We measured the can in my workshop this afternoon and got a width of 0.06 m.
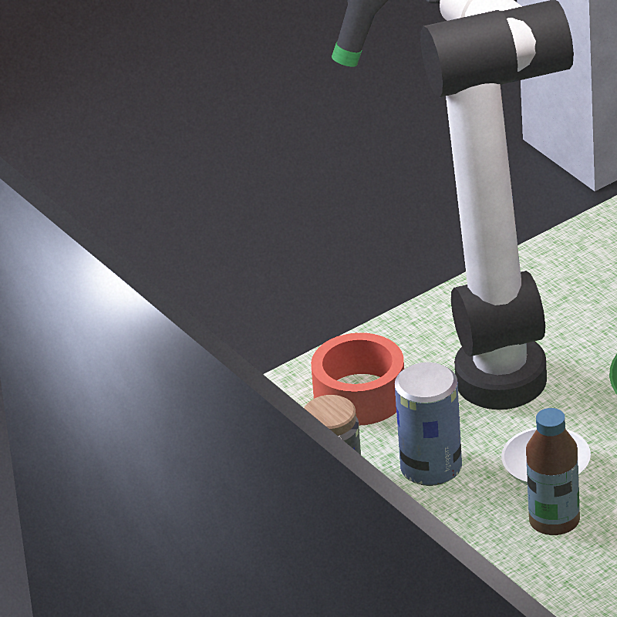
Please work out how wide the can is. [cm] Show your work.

Physical size = 6.0 cm (as stated)
So the width is 6.0 cm.
